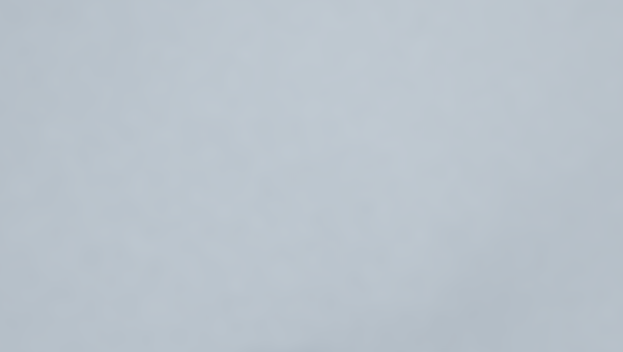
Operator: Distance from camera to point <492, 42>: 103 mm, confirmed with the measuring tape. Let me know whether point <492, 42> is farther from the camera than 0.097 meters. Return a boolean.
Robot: true
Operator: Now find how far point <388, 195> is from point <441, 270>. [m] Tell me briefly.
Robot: The distance from point <441, 270> to point <388, 195> is 0.022 meters.
